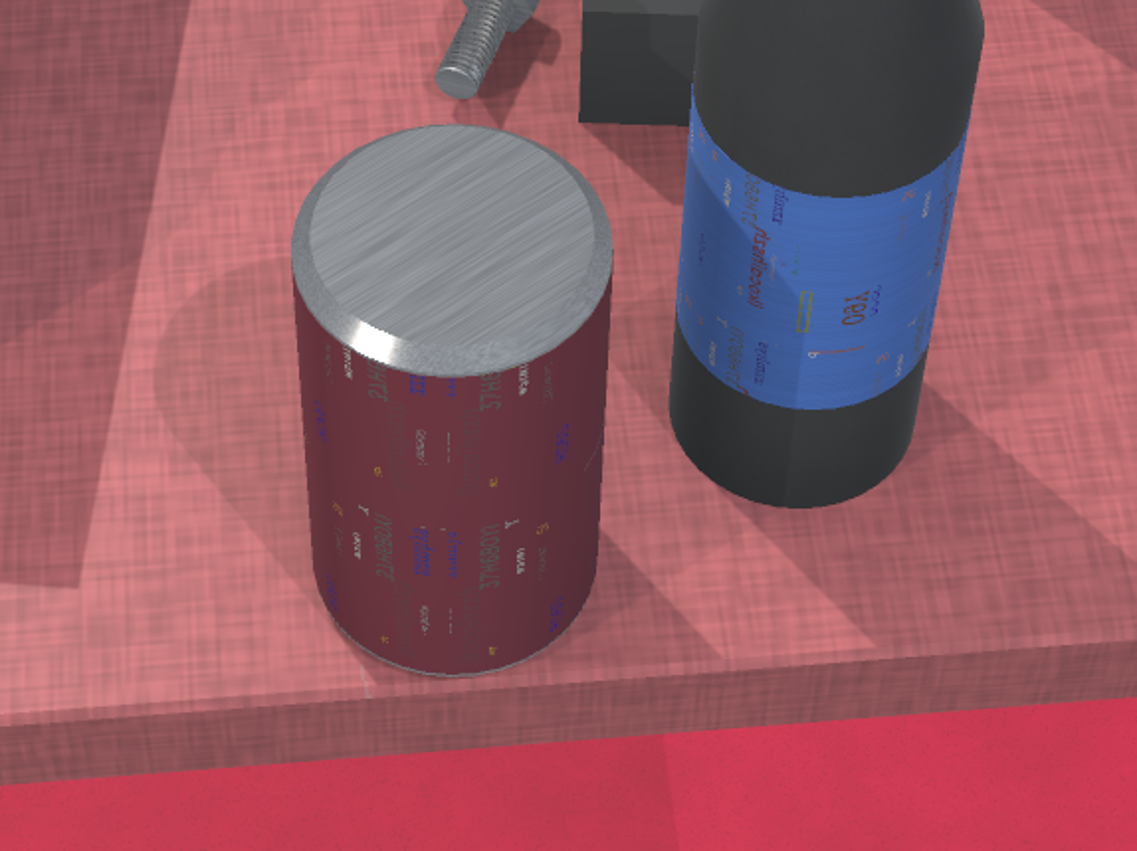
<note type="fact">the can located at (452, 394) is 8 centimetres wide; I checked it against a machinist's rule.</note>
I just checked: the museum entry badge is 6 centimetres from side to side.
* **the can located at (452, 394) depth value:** 79 centimetres
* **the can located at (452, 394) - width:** 8 centimetres
